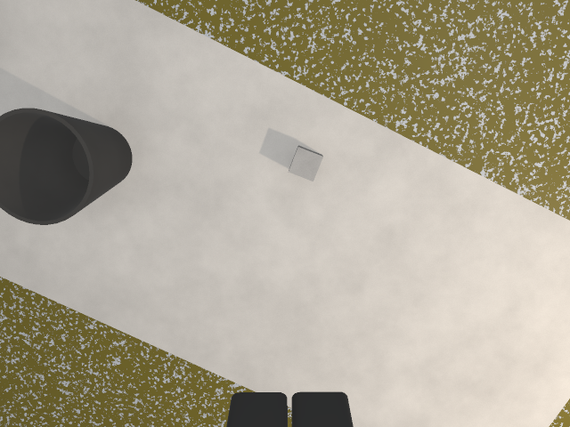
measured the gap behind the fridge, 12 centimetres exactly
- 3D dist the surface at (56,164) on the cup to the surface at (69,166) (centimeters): 1.6
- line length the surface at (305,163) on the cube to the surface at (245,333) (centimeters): 19
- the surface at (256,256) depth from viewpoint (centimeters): 41.9
